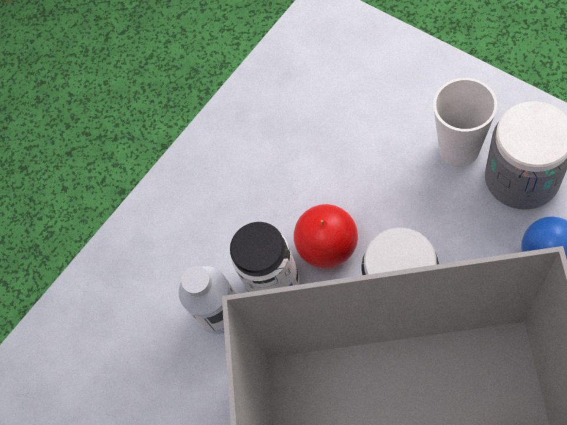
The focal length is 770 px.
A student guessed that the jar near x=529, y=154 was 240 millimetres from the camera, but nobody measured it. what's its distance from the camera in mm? The distance between the lens and the jar near x=529, y=154 is 823 millimetres.
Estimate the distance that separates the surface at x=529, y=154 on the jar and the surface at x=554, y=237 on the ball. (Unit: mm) The distance from the surface at x=529, y=154 on the jar to the surface at x=554, y=237 on the ball is 93 millimetres.
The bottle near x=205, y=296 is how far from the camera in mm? Along the camera's viewing axis, the bottle near x=205, y=296 is 823 millimetres out.
